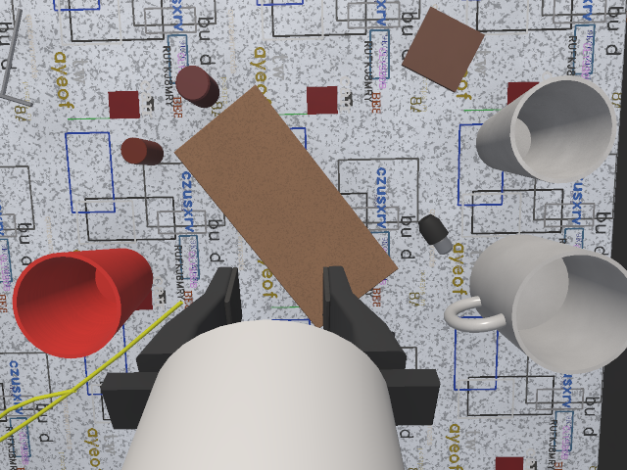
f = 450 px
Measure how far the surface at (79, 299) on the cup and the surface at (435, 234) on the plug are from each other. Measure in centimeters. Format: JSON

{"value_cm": 30.5}

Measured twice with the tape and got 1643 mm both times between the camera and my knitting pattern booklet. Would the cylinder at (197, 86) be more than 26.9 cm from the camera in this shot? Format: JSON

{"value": true}

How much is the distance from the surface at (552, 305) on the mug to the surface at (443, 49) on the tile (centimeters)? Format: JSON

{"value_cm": 24.3}

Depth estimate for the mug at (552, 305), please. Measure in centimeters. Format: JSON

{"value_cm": 40.4}

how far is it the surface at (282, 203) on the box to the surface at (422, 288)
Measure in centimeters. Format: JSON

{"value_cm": 14.9}

